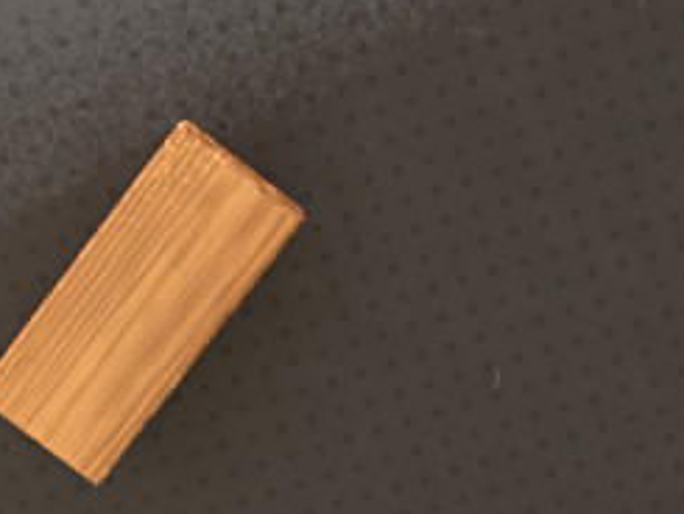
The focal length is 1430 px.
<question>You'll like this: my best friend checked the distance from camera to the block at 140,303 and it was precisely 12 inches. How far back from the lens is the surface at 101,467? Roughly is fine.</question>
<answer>12 inches</answer>
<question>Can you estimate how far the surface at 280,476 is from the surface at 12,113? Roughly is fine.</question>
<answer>4 inches</answer>
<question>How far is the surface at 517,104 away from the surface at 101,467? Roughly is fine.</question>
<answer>5 inches</answer>
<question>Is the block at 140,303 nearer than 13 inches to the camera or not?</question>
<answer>yep</answer>
